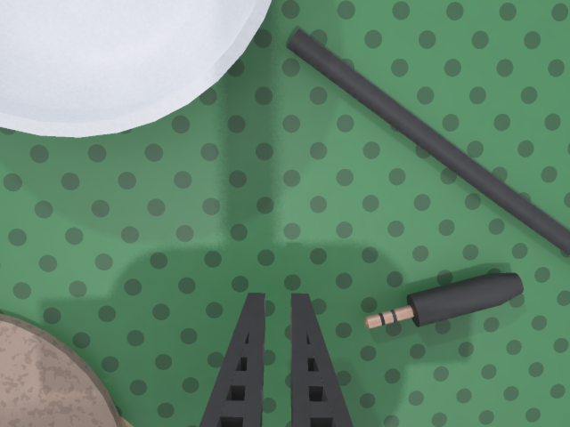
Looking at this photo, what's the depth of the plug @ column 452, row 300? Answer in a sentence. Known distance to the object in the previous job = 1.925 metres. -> Seen from the camera, the plug @ column 452, row 300 lies at a depth of 0.139 metres.
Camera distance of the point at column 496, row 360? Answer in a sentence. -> The point at column 496, row 360 has a depth from the camera of 0.153 metres.
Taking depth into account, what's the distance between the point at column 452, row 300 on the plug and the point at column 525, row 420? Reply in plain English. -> Straight-line distance, the point at column 452, row 300 on the plug to the point at column 525, row 420: 0.052 metres.
